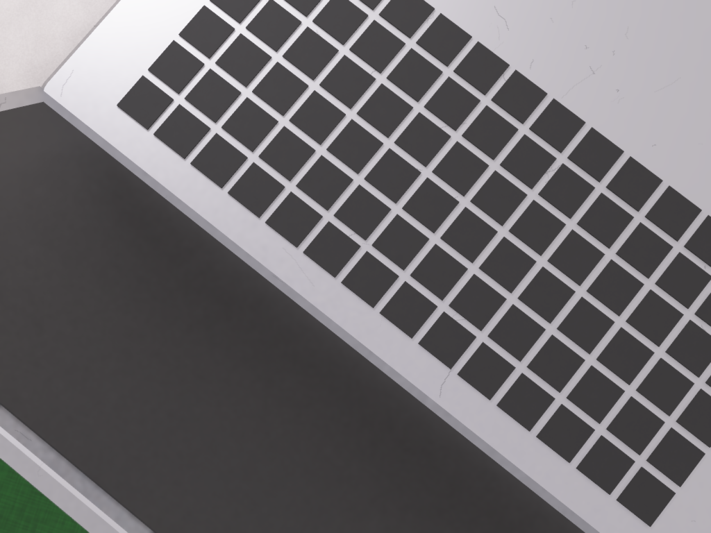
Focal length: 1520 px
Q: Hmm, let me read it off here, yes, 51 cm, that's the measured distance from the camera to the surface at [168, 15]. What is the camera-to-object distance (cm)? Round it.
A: 51 cm
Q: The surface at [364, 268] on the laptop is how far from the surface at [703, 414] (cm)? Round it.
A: 12 cm
